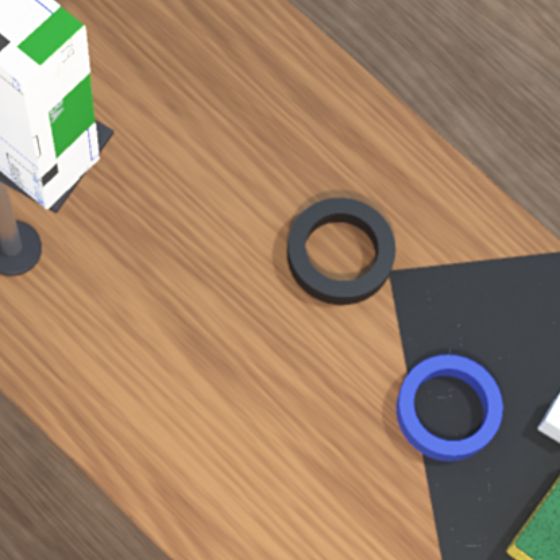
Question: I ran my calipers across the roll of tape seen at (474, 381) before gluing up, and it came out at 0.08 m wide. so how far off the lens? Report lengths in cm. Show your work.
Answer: Real span ≈ 8.0 cm (as stated)
Edges: (405, 379), (492, 437)
Span in the image = √((492 − 405)² + (437 − 379)²) = 105 px
Focal length ≈ 1400 px
Depth = focal length × real span / span in the image = 1400 × 8.0 / 105 = 106.7 cm
